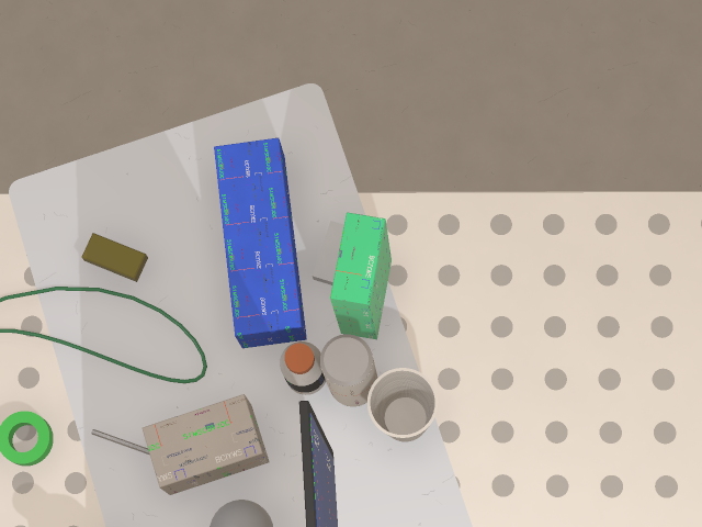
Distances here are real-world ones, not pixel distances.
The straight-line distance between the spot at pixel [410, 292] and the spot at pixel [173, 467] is 1 ft.
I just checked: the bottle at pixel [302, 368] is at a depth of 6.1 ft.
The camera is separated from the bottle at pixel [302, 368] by 6.1 ft.
